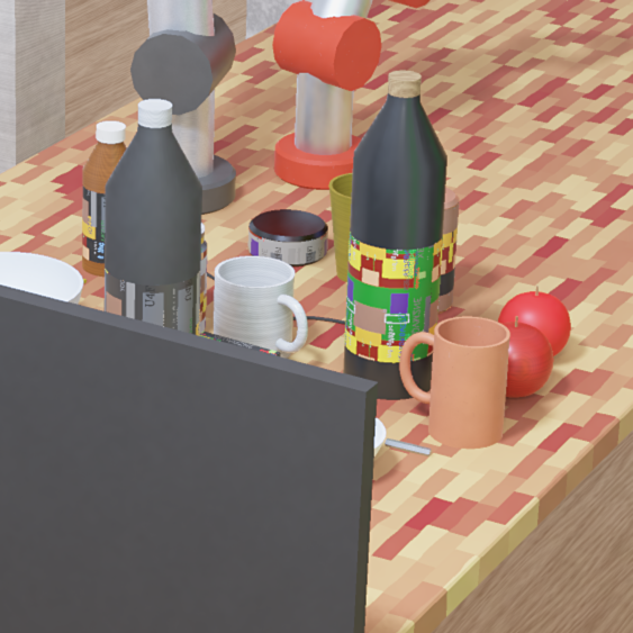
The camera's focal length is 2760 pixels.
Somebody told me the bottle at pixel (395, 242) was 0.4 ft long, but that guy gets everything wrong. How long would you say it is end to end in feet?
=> About 1 ft
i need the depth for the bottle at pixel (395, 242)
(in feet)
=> About 8.4 ft
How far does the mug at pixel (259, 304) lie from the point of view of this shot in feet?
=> About 8.8 ft
